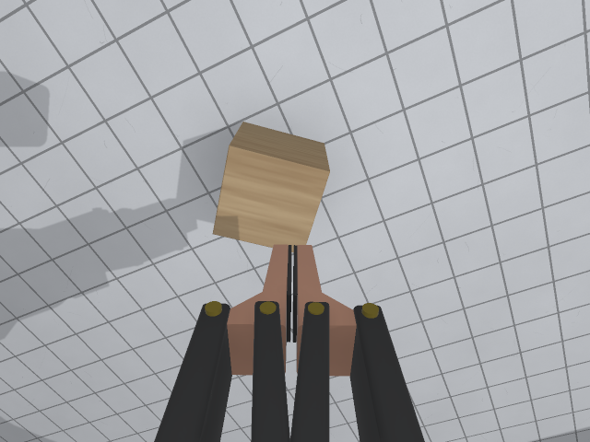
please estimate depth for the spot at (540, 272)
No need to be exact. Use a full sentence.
Along the camera's viewing axis, the spot at (540, 272) is 26 centimeters out.
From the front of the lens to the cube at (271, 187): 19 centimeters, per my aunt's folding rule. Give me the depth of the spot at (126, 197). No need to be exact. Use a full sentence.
Measured from the camera, the spot at (126, 197) is 25 centimeters away.
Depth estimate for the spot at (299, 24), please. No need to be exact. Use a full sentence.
The camera sees the spot at (299, 24) at a depth of 20 centimeters.
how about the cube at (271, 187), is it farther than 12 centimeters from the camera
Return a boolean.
true
